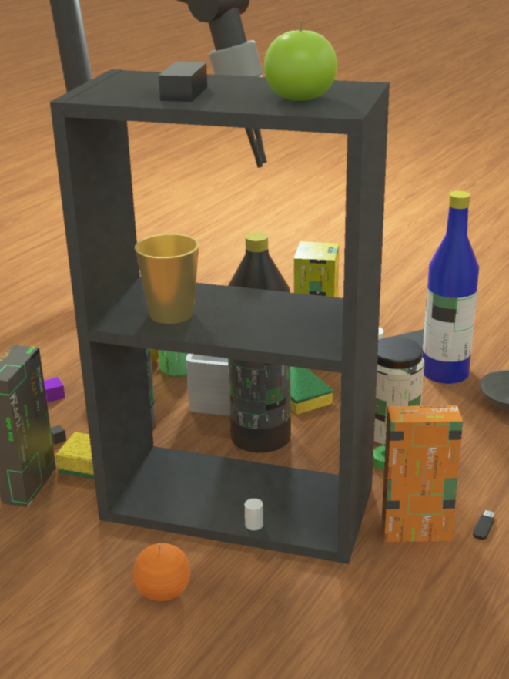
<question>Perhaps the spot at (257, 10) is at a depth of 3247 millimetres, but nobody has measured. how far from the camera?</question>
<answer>4699 millimetres or so.</answer>
